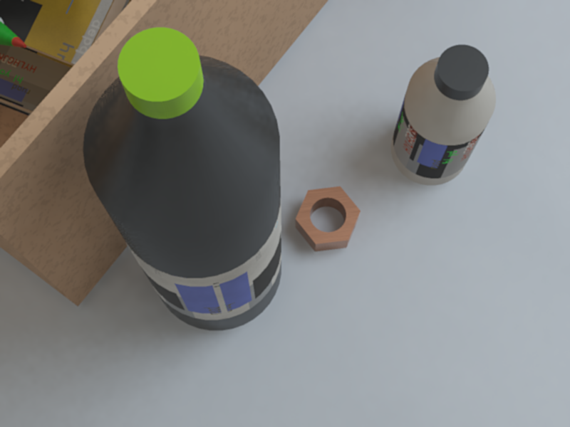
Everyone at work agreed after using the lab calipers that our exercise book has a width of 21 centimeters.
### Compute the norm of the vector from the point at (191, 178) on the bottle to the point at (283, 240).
~26.9 centimeters

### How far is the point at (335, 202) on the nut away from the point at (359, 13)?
~15.6 centimeters

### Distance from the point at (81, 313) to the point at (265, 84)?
~21 centimeters

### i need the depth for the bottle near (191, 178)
~37.7 centimeters

